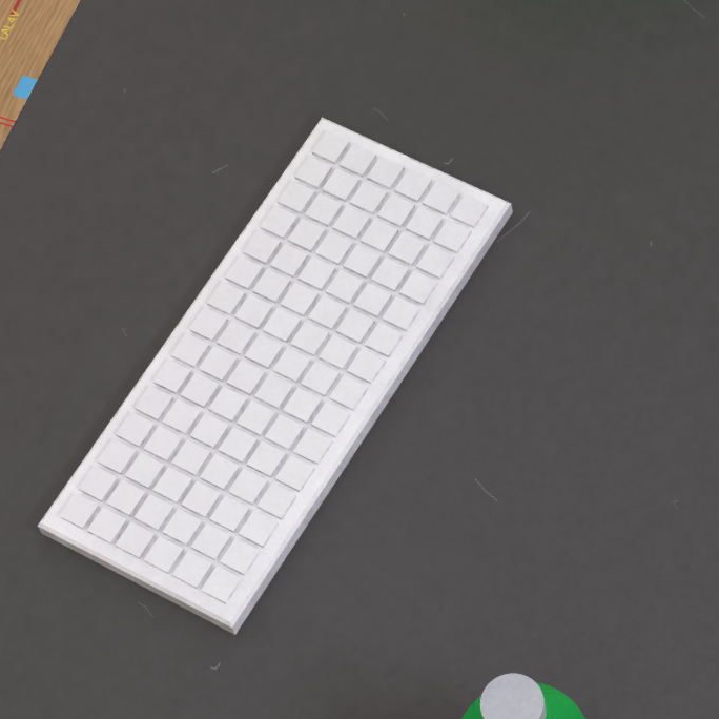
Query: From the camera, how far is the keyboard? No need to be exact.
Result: Close to 165 cm.
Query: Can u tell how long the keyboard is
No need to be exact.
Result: Roughly 30 cm.
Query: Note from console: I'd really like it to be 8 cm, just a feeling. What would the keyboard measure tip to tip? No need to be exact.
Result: Roughly 30 cm at its longest.
